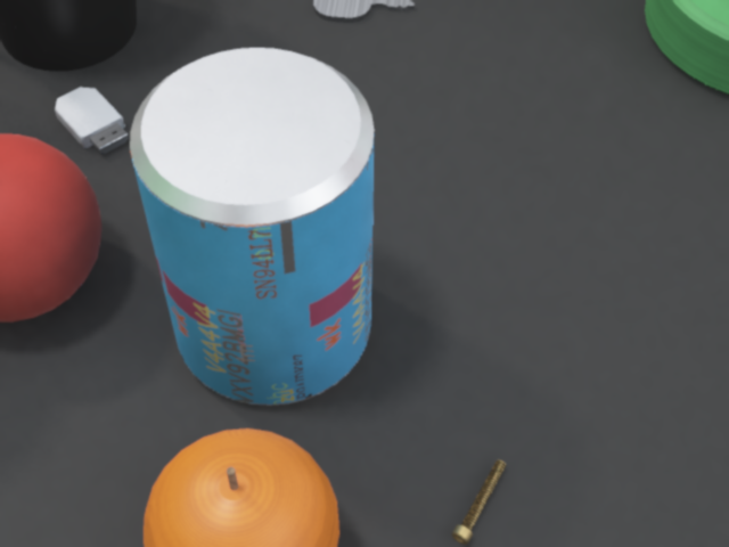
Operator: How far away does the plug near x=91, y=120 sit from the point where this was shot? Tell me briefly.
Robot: 46.7 cm or so.
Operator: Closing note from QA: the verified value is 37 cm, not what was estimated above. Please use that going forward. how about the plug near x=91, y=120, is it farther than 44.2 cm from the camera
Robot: no
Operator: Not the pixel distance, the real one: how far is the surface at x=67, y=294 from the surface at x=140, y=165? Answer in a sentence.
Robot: It comes to 7.8 cm.
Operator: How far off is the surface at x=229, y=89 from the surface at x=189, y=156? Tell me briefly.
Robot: Straight line: 2.4 cm.
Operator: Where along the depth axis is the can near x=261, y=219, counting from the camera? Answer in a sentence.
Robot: That's 24.2 cm.
